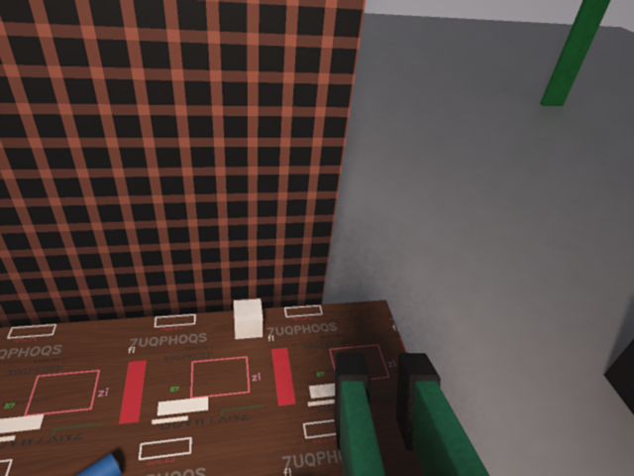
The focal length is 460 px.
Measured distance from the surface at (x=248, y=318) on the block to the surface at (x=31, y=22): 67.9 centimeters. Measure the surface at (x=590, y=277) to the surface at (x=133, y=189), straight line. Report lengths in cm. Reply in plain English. It comes to 227.2 centimeters.
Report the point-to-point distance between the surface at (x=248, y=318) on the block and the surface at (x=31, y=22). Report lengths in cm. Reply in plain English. 67.9 centimeters
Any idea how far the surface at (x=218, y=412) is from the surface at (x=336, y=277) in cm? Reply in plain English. I get 157.7 centimeters.
